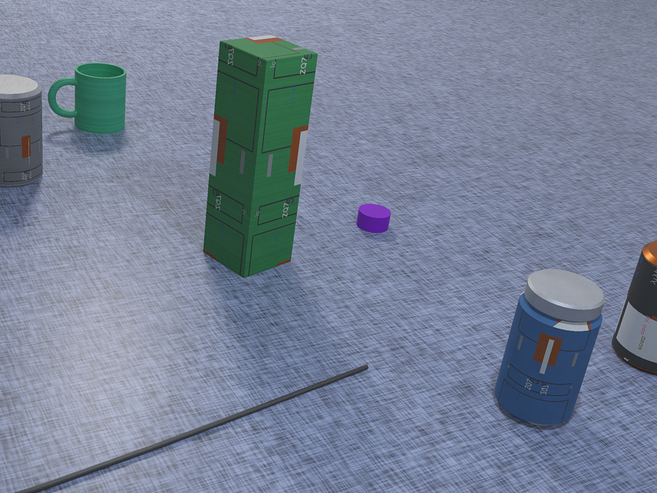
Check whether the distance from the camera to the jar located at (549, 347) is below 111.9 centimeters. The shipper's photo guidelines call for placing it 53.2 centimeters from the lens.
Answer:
yes
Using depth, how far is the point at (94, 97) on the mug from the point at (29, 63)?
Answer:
roughly 30.7 centimeters
